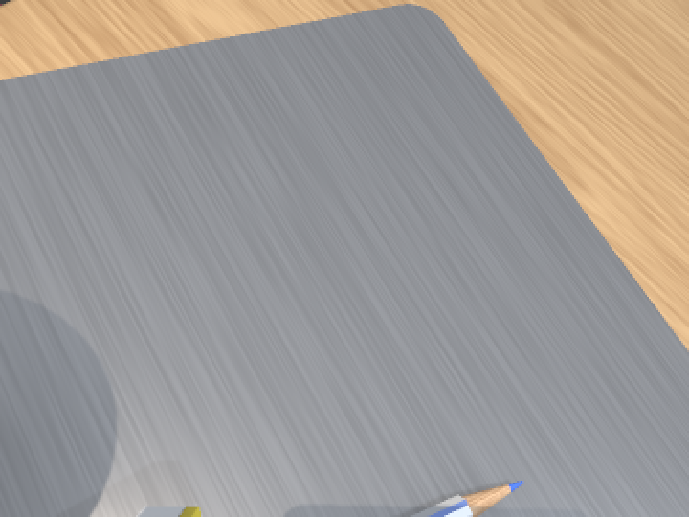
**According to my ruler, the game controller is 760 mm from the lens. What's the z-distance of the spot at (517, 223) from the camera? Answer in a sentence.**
Its depth is about 294 mm.

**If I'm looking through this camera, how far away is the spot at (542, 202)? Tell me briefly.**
303 mm from the camera.

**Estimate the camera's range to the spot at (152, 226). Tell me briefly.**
260 mm.

